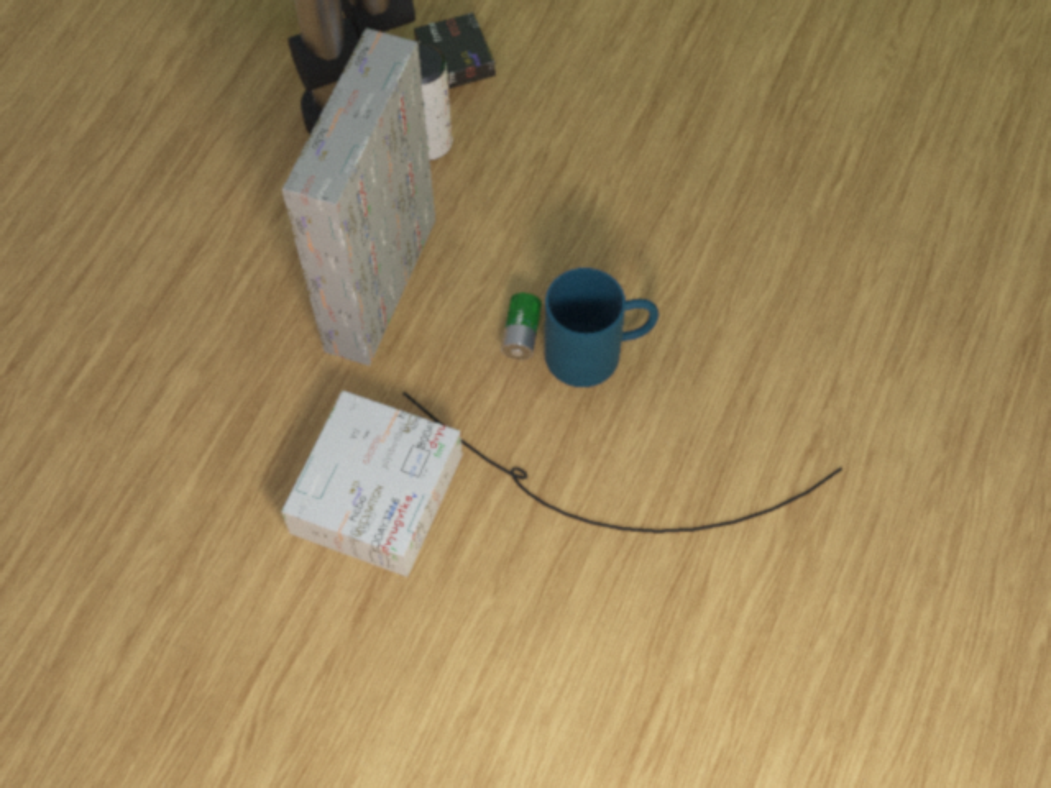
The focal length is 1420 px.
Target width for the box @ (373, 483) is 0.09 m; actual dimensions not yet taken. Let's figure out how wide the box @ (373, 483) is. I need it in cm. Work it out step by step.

Depth ≈ 133.6 cm
Edges: (311, 454), (437, 510)
Span in the image = √((437 - 311)² + (510 - 454)²) = 138 px
Actual span = depth × span in the image / focal length = 133.6 × 138 / 1420 = 13.0 cm
